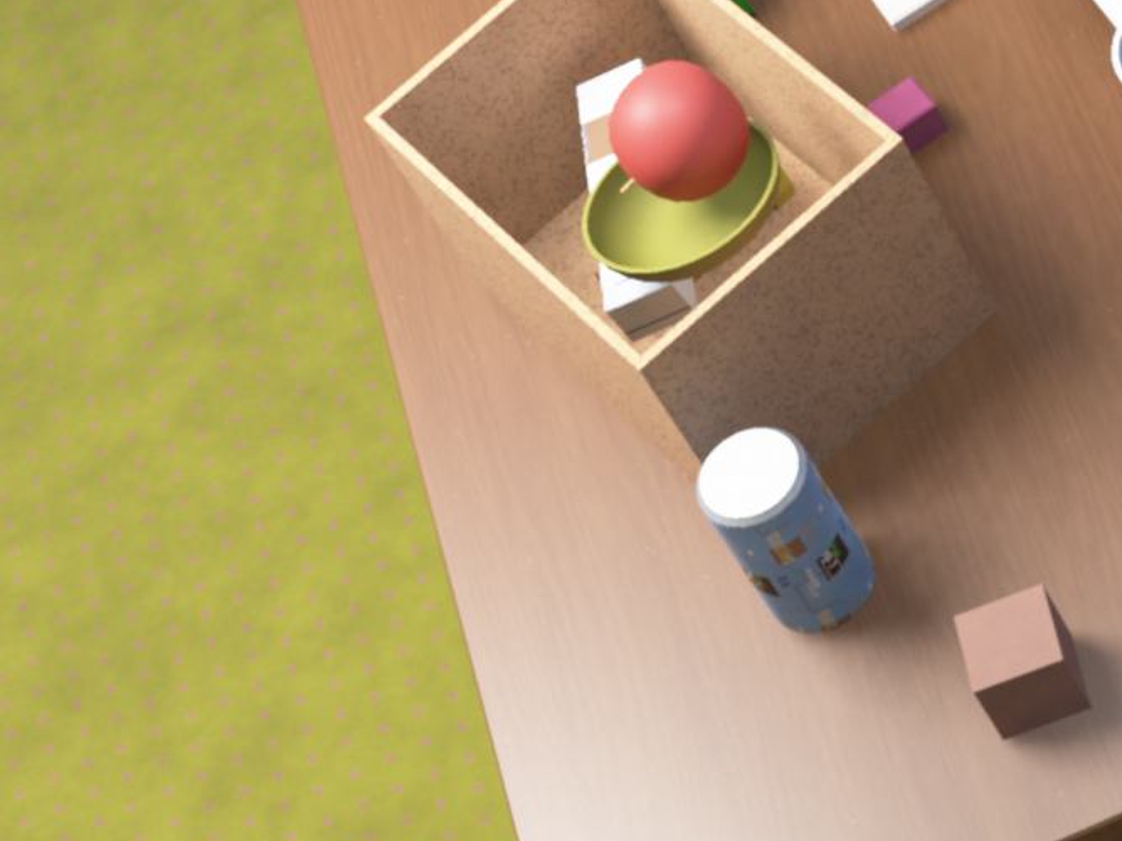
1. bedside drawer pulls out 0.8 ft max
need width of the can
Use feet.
0.2 ft.
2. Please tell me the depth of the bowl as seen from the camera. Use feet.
8.6 ft.
